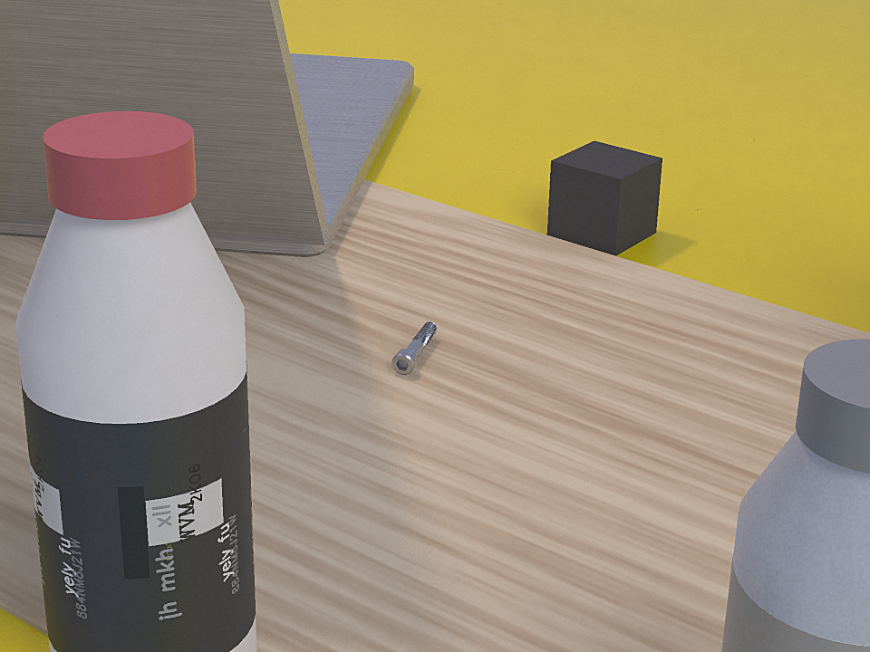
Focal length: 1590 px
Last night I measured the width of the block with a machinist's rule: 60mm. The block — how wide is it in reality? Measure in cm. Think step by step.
Physical span ~ 6.0 cm (given)
There's nothing to calculate: the width is 6.0 cm.
